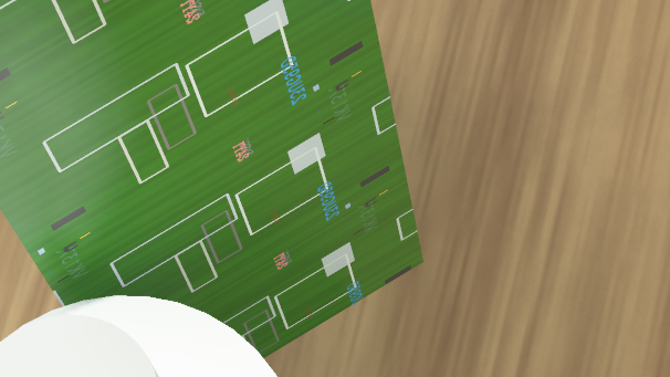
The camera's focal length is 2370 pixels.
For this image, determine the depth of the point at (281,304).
Roughly 48.2 centimeters

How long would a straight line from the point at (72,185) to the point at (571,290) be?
Roughly 14.8 centimeters

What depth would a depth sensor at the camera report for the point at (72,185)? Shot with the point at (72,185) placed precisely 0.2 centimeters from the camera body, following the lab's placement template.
That 0.2 centimeters doesn't fit this picture. I'd estimate 38.8 centimeters.

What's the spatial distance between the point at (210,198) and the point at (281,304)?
Roughly 6.5 centimeters

